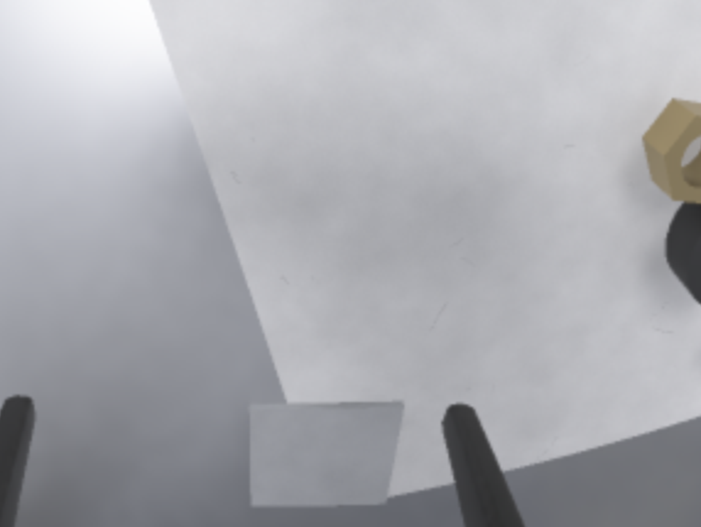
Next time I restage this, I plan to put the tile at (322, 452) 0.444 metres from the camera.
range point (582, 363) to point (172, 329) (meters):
0.209
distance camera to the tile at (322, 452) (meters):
0.36
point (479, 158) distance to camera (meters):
0.285
